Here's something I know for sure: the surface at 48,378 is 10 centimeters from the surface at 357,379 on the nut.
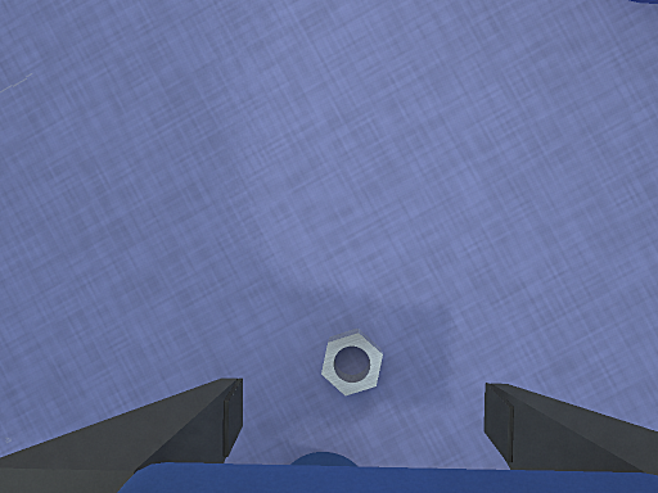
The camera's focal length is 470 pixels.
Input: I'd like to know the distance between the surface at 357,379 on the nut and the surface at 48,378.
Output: 10 centimeters.
